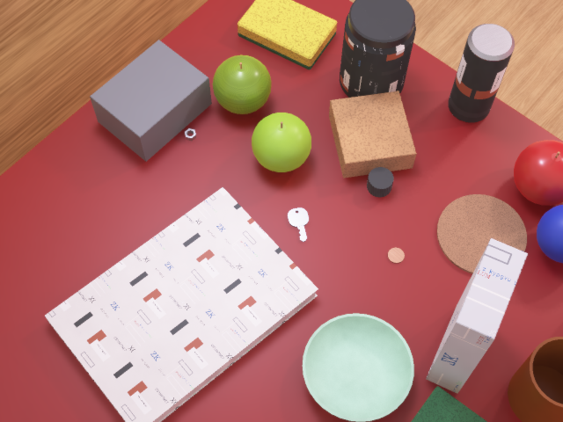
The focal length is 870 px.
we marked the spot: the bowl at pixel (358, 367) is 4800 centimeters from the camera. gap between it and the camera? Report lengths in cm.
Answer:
I think there's been a mix-up: it looks like 93.3 centimeters, not 4800 centimeters.
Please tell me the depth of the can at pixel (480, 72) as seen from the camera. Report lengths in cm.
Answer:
98.9 centimeters
